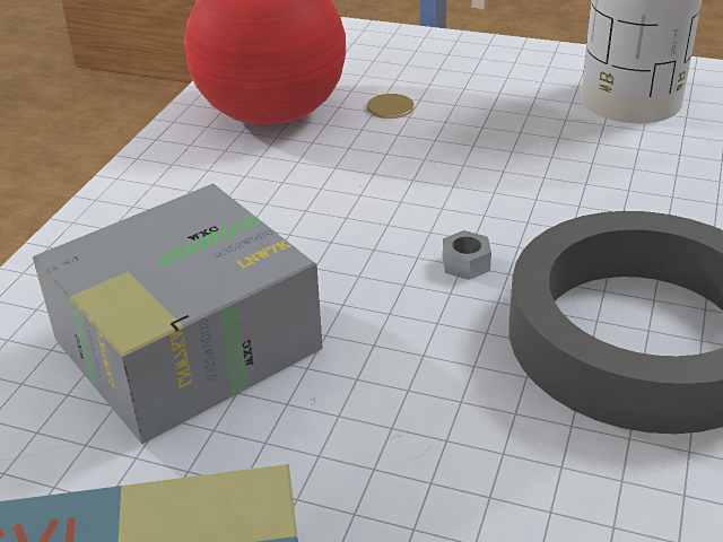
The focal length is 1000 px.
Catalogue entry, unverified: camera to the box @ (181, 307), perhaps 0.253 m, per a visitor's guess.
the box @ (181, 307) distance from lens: 0.343 m
